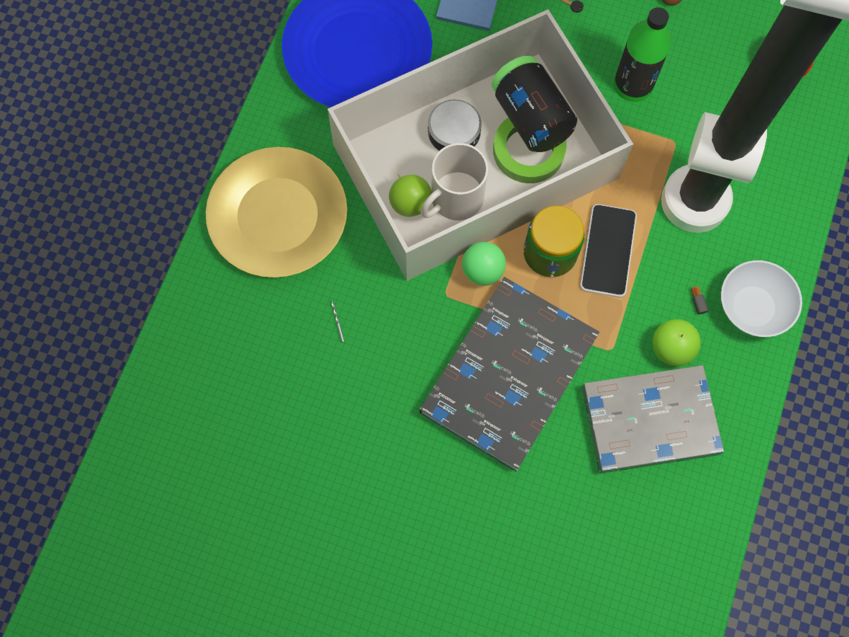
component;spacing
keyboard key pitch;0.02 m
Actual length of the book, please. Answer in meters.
approx. 0.25 m

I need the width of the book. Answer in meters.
approx. 0.17 m

